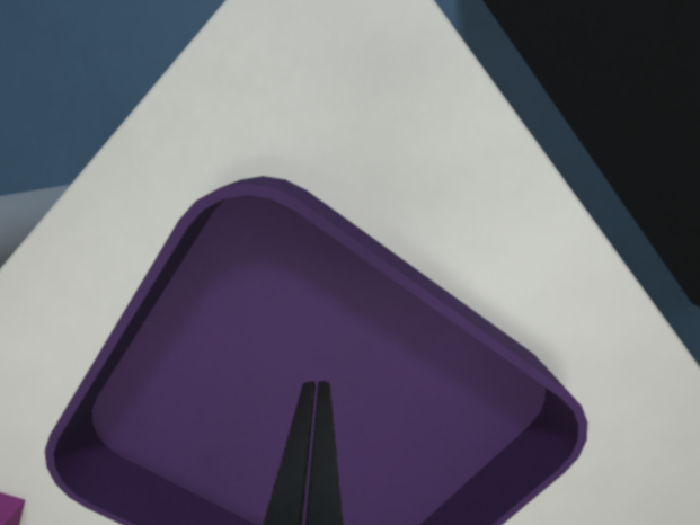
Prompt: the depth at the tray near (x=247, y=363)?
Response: The camera sees the tray near (x=247, y=363) at a depth of 23 cm.

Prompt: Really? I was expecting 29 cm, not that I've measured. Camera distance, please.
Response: The tray near (x=247, y=363) is at a depth of 23 cm.

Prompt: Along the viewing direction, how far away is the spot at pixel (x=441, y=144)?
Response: Measured from the camera, the spot at pixel (x=441, y=144) is 19.5 cm away.

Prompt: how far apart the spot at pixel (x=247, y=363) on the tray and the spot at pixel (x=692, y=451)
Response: The distance from the spot at pixel (x=247, y=363) on the tray to the spot at pixel (x=692, y=451) is 31.2 cm.

